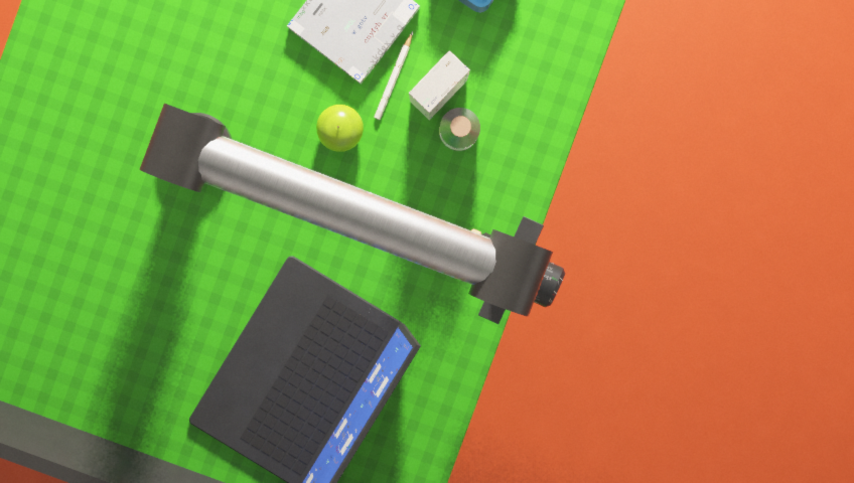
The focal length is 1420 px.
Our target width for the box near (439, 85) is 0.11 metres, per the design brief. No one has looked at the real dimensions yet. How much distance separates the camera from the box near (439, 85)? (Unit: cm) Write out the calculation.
Real span ≈ 4.7 cm
Edges: (427, 73), (450, 96)
Apparent span = sqrt((450 - 427)^2 + (96 - 73)^2) = 33 px
Distance from the camera = focal length * real span / apparent span = 1420 * 4.7 / 33 = 202.2 cm
